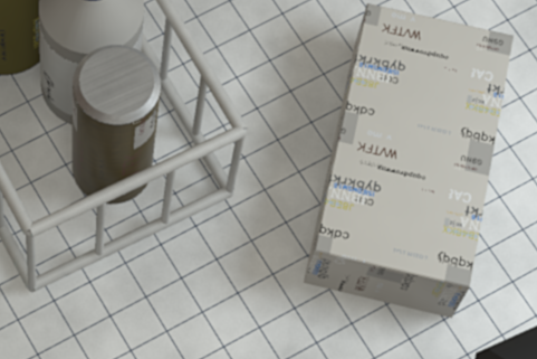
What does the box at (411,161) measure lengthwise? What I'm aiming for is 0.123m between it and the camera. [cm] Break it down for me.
Distance from the camera ≈ 119.9 cm
Edges: (382, 301), (443, 20)
Size in pixels = √((443 − 382)² + (301 − 20)²) = 288 px
Focal length ≈ 1860 px
Actual size = distance from the camera × size in pixels / focal length = 119.9 × 288 / 1860 = 18.6 cm
